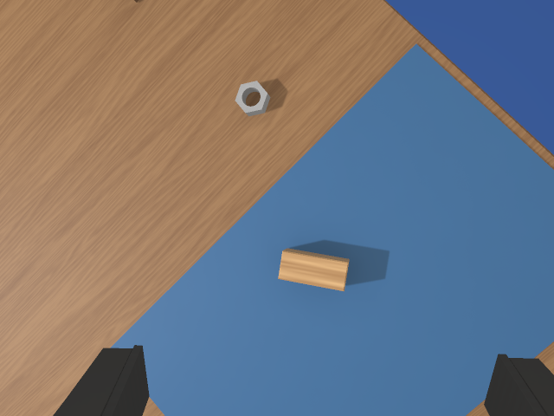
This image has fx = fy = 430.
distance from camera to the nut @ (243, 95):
38.5 centimetres
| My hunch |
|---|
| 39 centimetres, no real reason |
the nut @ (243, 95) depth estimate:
38.5 centimetres
